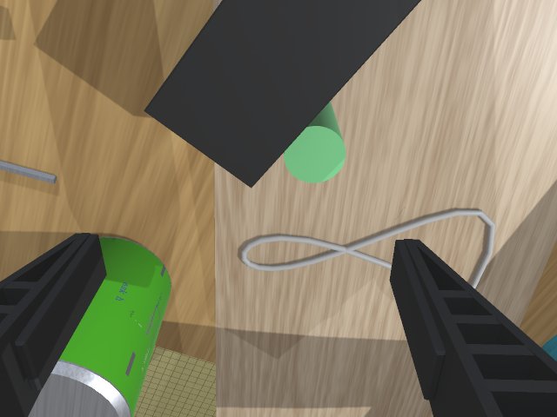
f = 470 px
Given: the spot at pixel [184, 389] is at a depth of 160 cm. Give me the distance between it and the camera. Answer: 160 cm.
